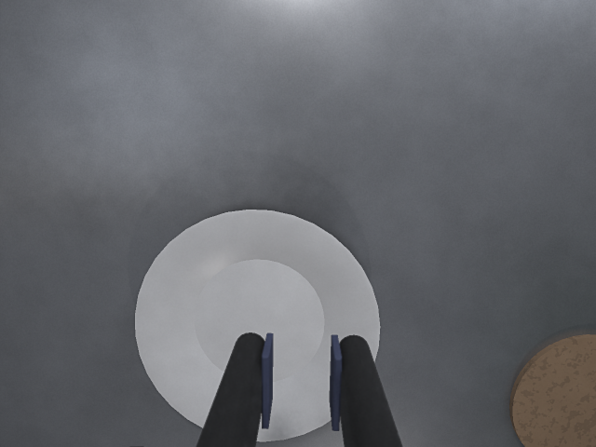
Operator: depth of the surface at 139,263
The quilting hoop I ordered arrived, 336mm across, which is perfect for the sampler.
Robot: 251mm.
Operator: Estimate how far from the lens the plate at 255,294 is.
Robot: 248mm.
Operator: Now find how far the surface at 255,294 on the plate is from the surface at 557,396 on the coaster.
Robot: 199mm.
